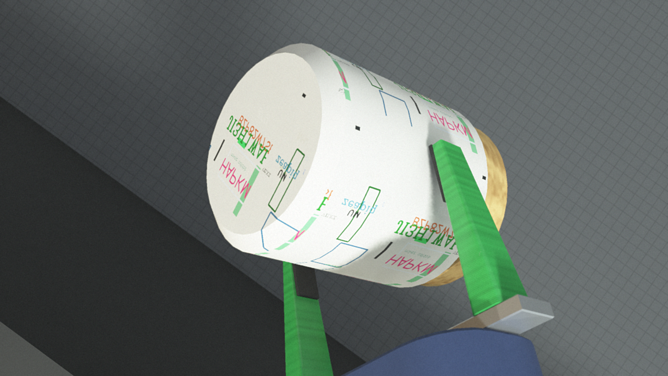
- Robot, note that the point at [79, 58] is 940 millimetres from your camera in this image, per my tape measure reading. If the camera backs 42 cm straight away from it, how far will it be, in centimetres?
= 136
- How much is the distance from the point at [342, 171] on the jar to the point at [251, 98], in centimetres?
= 4.5
